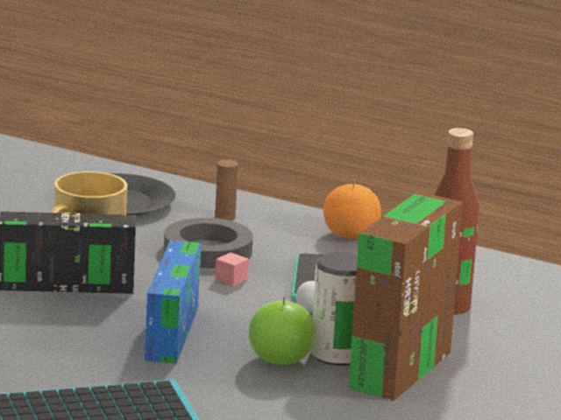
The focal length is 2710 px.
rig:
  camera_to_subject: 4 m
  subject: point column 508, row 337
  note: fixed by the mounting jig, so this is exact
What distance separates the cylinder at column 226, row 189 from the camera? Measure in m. 4.4 m
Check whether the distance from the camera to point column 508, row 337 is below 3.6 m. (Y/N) N
